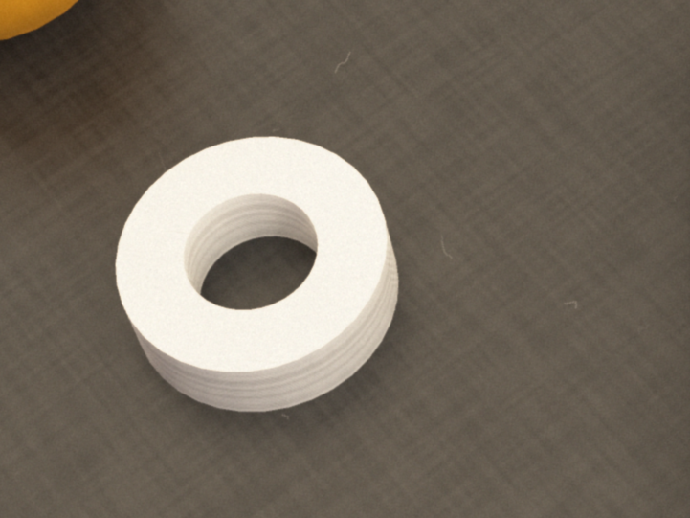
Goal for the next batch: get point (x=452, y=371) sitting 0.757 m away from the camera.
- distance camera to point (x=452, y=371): 0.618 m.
